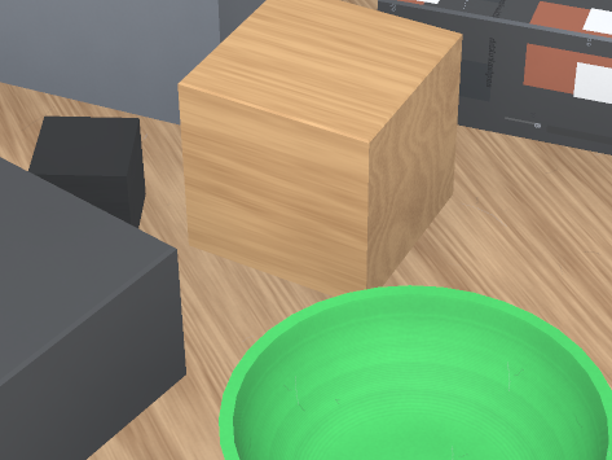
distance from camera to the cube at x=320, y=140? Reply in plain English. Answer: The camera is separated from the cube at x=320, y=140 by 38.9 cm.
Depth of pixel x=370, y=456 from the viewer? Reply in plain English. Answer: The depth of pixel x=370, y=456 is 37.1 cm.
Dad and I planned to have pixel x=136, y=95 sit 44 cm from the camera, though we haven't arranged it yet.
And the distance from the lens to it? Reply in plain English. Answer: Relative to the camera, pixel x=136, y=95 sits at a depth of 47.6 cm.
